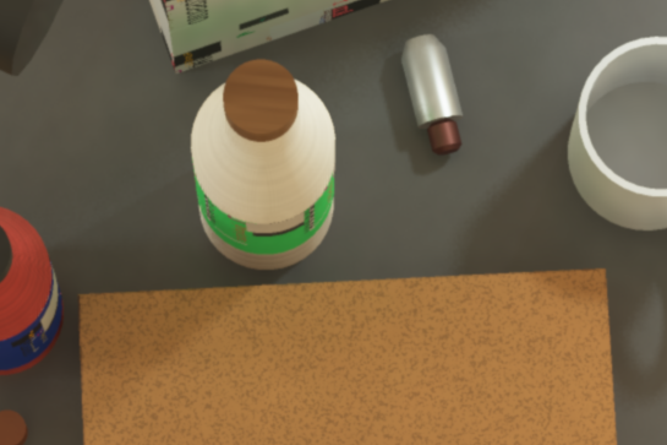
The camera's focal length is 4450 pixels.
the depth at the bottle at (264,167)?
6 ft
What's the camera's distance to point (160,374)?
6 ft
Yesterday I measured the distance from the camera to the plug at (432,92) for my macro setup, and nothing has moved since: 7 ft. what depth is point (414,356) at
7 ft
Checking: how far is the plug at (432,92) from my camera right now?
7 ft
